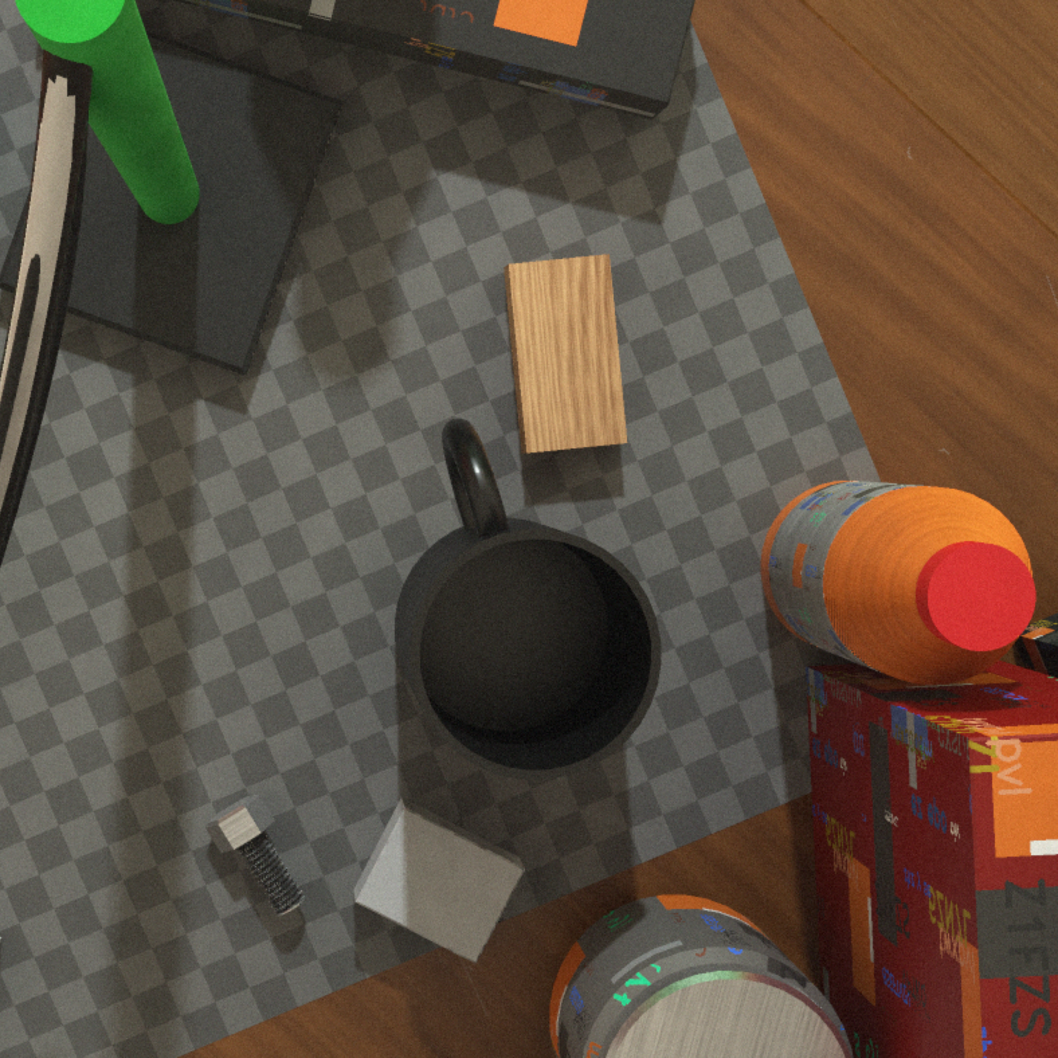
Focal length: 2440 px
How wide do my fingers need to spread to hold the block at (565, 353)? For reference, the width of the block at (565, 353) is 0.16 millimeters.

I think there's been a mix-up: it looks like 35 millimeters, not 0.16 millimeters.

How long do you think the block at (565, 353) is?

63 millimeters

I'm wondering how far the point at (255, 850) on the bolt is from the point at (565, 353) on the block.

198 millimeters

